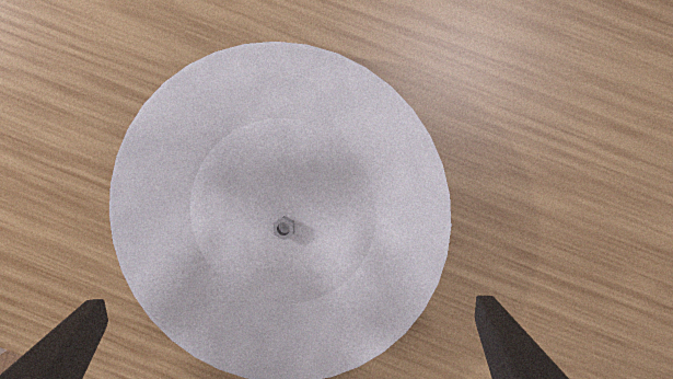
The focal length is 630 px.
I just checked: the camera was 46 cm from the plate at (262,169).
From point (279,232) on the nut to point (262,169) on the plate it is 4.8 cm.
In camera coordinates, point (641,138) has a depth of 43.2 cm.
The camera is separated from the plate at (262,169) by 46 cm.
